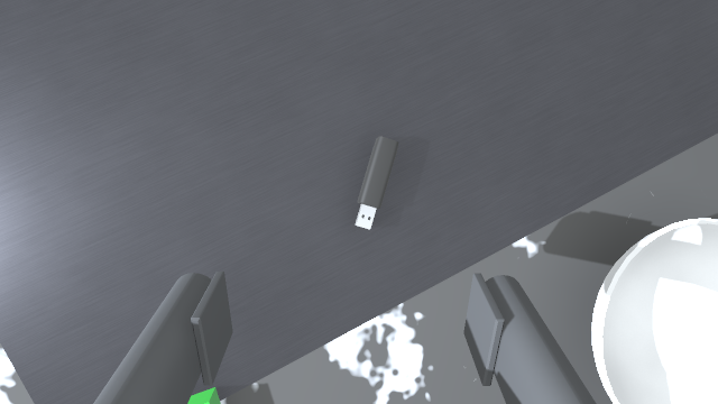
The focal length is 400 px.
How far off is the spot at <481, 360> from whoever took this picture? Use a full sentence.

The spot at <481, 360> has a depth from the camera of 4.2 in.

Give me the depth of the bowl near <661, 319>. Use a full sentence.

In camera coordinates, the bowl near <661, 319> has a depth of 9.7 in.

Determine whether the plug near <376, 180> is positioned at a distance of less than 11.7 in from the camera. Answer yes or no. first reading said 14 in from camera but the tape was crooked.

yes

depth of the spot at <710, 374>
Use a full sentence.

The camera sees the spot at <710, 374> at a depth of 9.5 in.

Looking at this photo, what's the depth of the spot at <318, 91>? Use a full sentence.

Along the camera's viewing axis, the spot at <318, 91> is 8.5 in out.

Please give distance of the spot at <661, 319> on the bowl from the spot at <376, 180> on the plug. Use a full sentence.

A string stretched from the spot at <661, 319> on the bowl to the spot at <376, 180> on the plug would measure 7.9 in.

